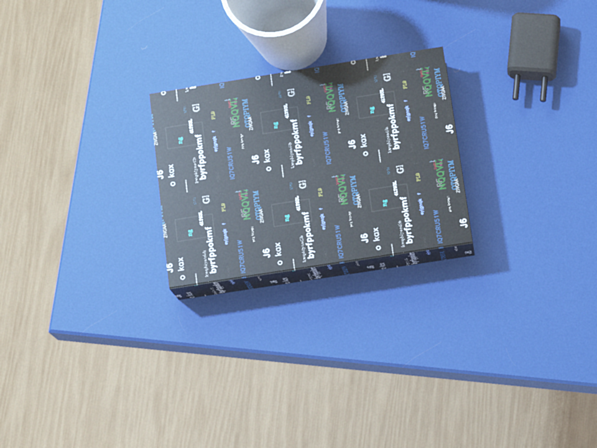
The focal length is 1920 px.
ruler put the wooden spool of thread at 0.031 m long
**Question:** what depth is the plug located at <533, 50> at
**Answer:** 1.32 m

